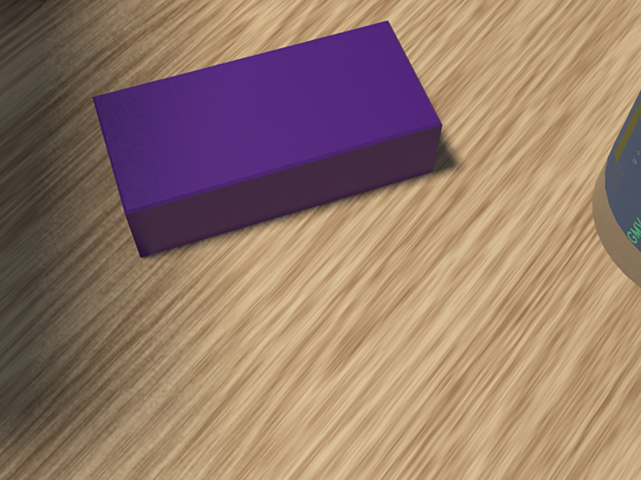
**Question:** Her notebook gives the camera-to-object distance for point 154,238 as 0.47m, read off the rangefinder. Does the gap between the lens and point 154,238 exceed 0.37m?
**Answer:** Yes

